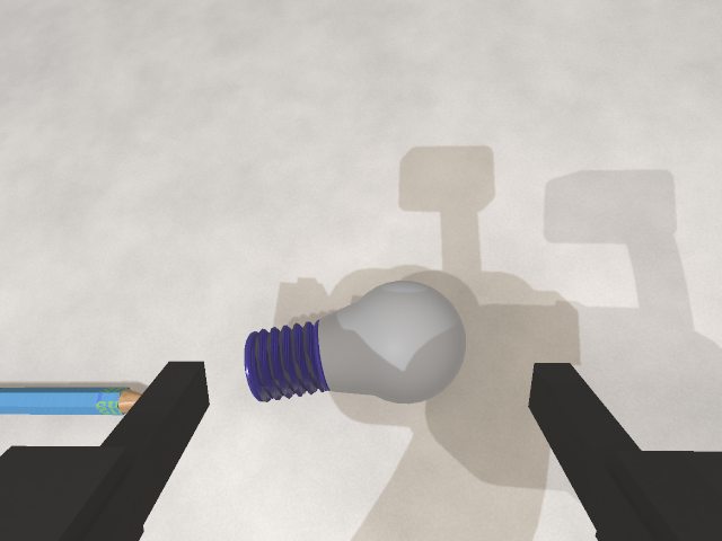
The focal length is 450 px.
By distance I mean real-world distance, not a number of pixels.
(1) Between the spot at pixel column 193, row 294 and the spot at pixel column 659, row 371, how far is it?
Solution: It comes to 18.6 centimetres.
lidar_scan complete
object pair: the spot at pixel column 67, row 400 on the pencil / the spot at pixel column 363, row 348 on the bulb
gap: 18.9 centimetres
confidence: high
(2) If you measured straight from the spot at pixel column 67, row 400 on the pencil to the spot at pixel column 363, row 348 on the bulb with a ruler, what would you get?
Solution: The answer is 18.9 centimetres.
